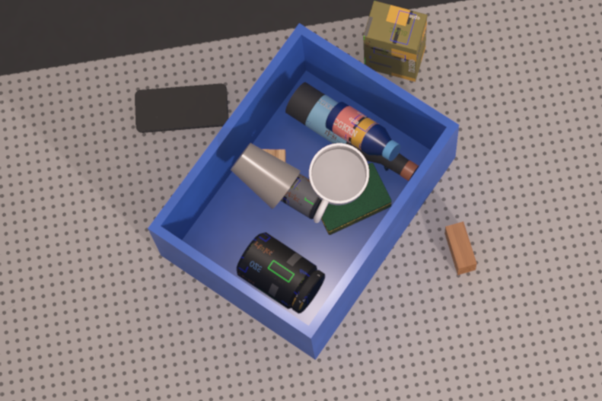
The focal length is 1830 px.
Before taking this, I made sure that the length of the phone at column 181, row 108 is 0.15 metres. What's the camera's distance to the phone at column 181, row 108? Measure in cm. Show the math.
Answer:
Physical size ≈ 15.0 cm, as given
Edges: (136, 111), (227, 104)
Size in pixels = √((227 − 136)² + (111 − 104)²) = 91 px
Depth = focal length × physical size / size in pixels = 1830 × 15.0 / 91 = 301.6 cm
